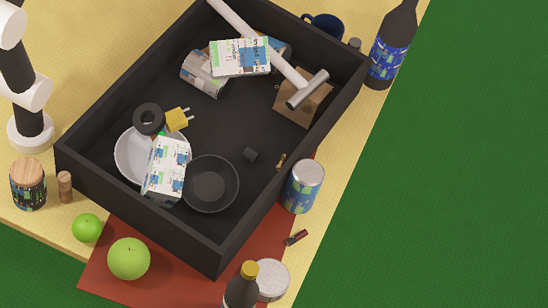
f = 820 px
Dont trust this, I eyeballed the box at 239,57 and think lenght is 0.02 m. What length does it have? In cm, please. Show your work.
Distance ≈ 172.1 cm
Edges: (210, 60), (268, 54)
Size in the image = √((268 − 210)² + (60 − 54)²) = 58 px
Actual size = distance × size in the image / focal length = 172.1 × 58 / 820 = 12.2 cm
